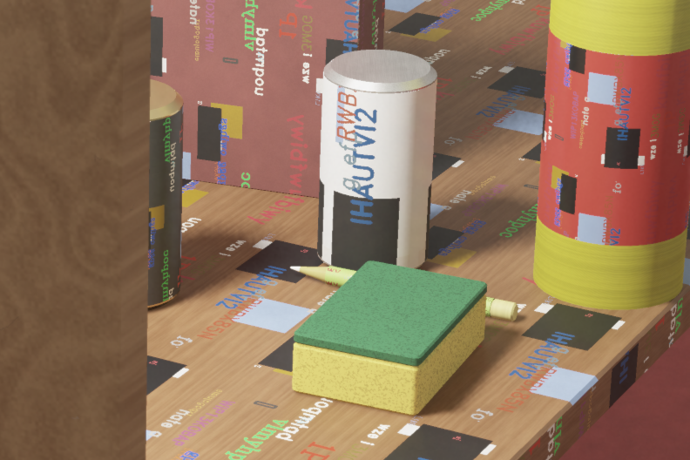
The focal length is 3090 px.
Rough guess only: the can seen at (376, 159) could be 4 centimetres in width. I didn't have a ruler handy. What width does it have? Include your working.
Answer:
Depth ≈ 179.7 cm
Endpoints: (321, 158), (432, 162)
Size in the image = √((432 − 321)² + (162 − 158)²) = 111 px
True size = depth × size in the image ÷ focal length = 179.7 × 111 ÷ 3090 = 6.5 cm
